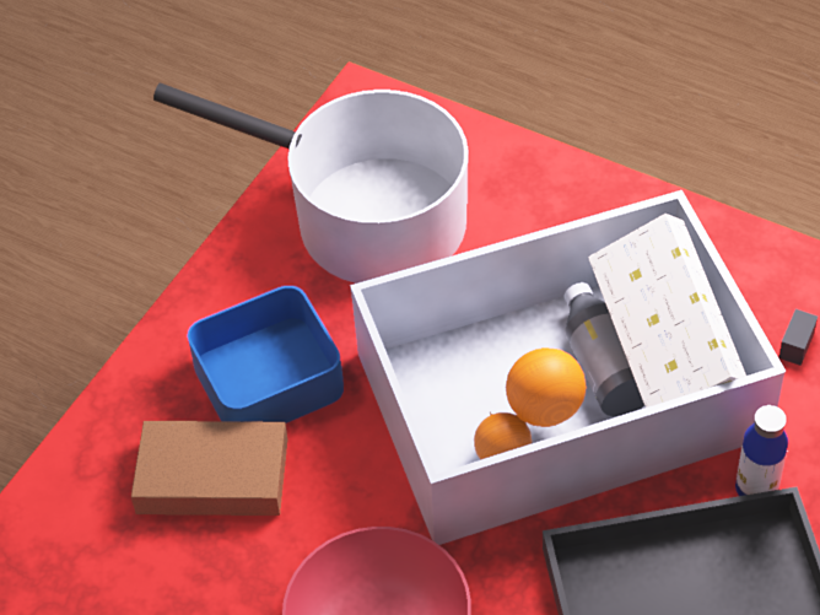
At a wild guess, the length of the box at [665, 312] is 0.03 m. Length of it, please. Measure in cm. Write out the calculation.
Distance ≈ 191.7 cm
Endpoints: (631, 233), (696, 392)
Span in pixels = √((696 − 631)² + (392 − 233)²) = 172 px
Focal length ≈ 1860 px
Actual span = distance × span in pixels ÷ focal length = 191.7 × 172 ÷ 1860 = 17.7 cm
